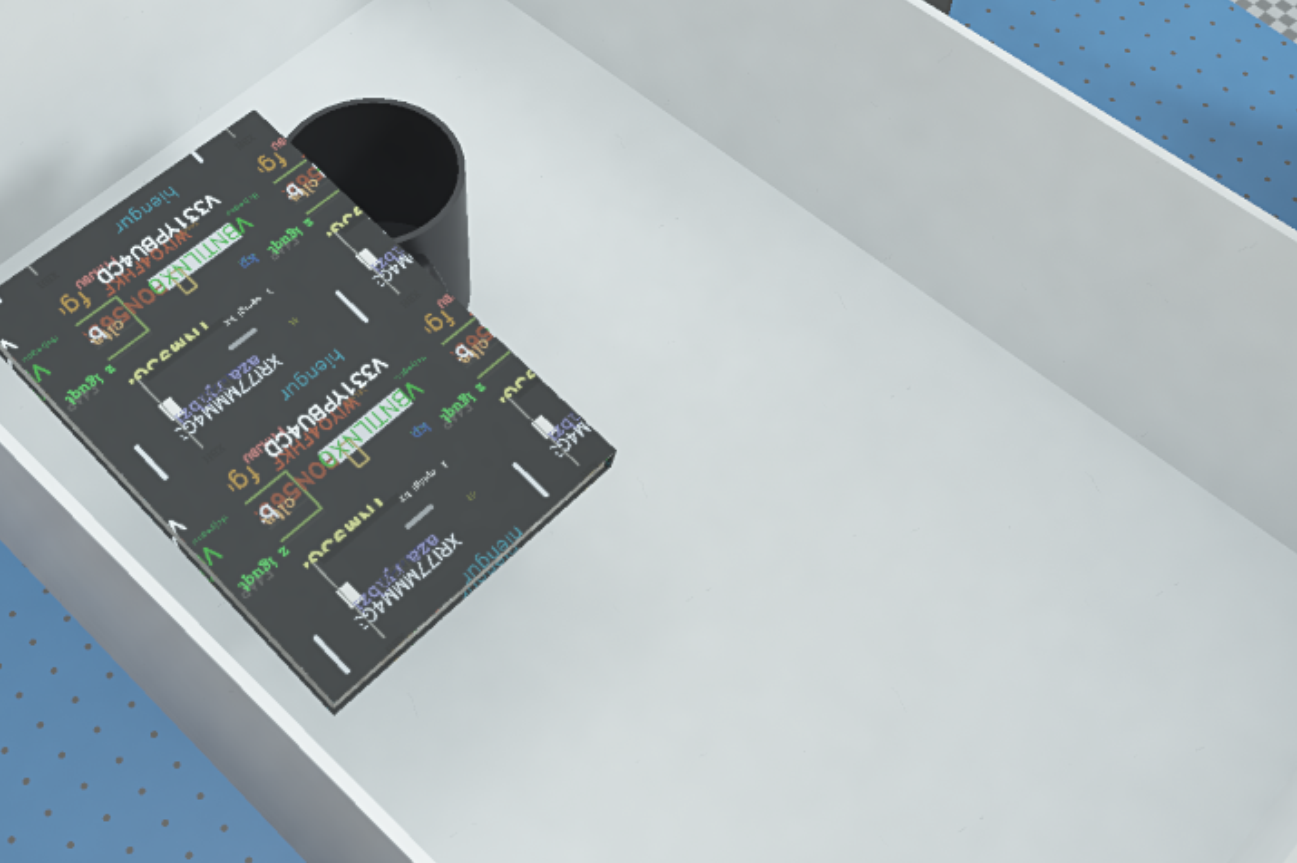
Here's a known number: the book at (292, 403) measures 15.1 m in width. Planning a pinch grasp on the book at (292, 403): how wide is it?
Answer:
It looks closer to 15.1 centimeters, so I'd double-check that 15.1 m.
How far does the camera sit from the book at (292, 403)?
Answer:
Roughly 69.1 centimeters from the viewpoint.
